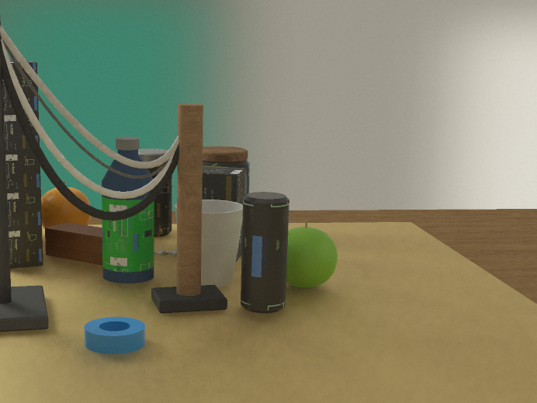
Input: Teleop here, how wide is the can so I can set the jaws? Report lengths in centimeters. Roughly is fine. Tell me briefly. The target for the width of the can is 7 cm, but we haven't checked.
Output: The can measures 5 cm across.
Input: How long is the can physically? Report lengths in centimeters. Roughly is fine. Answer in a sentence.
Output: The overall length of the can works out to 14 cm.
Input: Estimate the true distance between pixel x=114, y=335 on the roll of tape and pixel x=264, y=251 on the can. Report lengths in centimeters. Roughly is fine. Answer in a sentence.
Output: A straight line from pixel x=114, y=335 on the roll of tape to pixel x=264, y=251 on the can would be 21 cm long.
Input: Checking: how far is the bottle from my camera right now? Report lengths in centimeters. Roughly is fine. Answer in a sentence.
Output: The range from the camera to the bottle is 116 cm.
